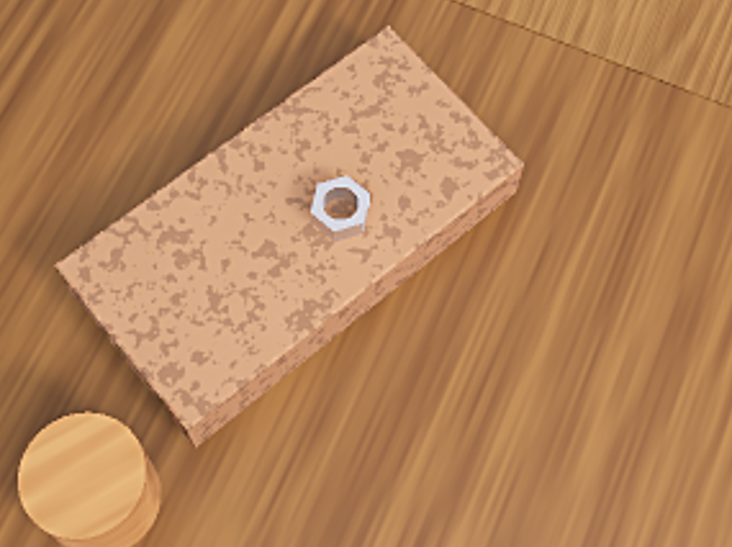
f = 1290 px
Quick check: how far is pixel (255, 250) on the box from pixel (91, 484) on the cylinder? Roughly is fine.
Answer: 8 centimeters
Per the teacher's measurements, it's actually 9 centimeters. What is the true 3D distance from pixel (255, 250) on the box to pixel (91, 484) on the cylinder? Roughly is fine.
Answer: 9 centimeters
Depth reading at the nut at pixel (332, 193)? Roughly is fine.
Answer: 42 centimeters
